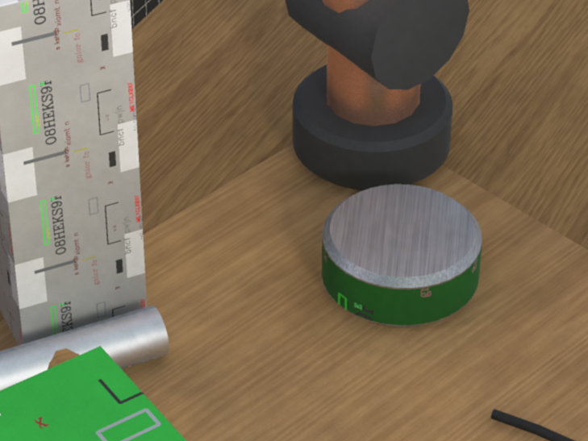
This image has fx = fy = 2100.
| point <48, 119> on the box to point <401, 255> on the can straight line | 0.209 m |
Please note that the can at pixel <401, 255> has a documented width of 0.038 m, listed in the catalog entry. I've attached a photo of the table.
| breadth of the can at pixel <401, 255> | 0.038 m |
